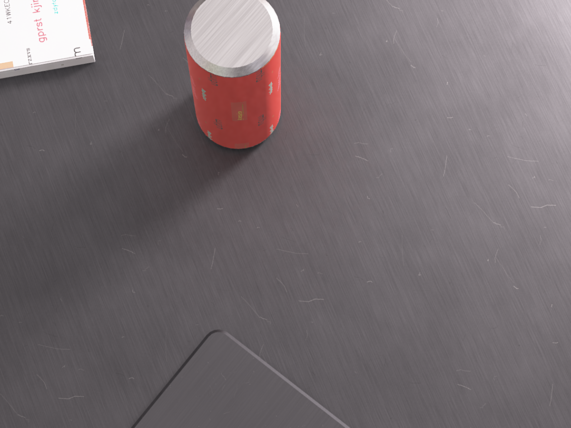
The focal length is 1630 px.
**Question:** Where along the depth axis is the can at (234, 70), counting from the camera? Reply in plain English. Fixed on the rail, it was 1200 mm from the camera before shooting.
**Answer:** According to the information above, 1200 mm.

